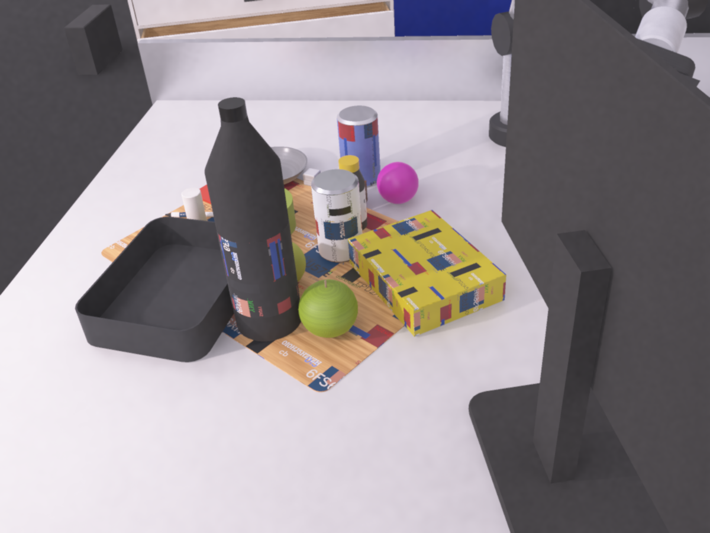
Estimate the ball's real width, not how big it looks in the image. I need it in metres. 0.065
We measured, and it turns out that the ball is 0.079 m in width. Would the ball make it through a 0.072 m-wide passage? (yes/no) no
